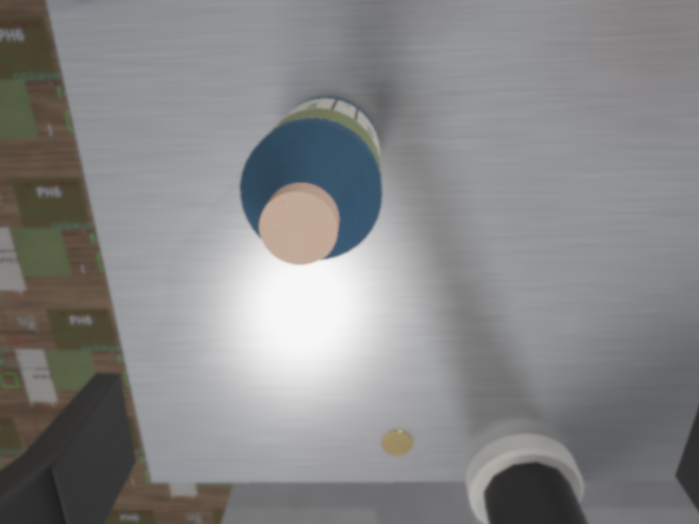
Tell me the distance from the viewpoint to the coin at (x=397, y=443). 0.443 metres
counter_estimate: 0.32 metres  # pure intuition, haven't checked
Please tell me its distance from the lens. 0.443 metres
